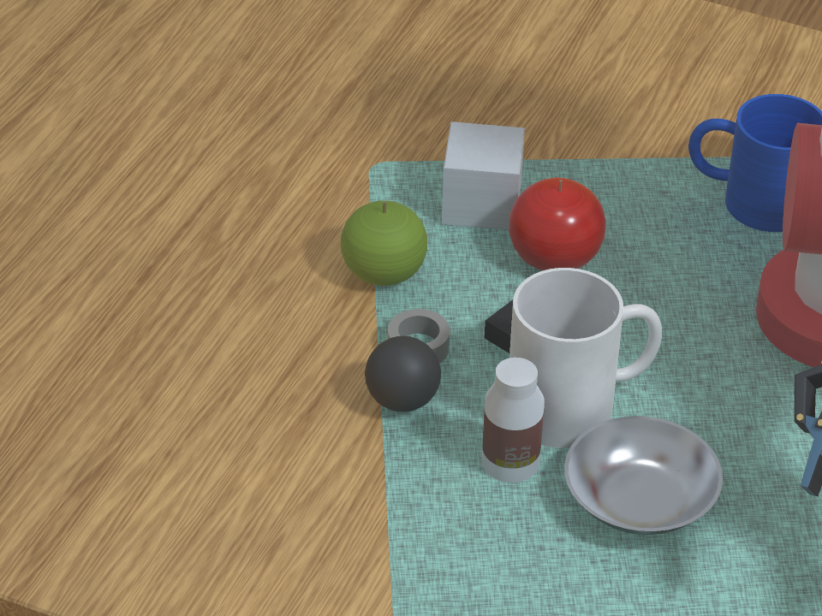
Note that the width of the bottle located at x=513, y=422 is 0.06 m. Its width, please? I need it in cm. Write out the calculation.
Actual size = 6.0 cm (your figure)
So the width is 6.0 cm.
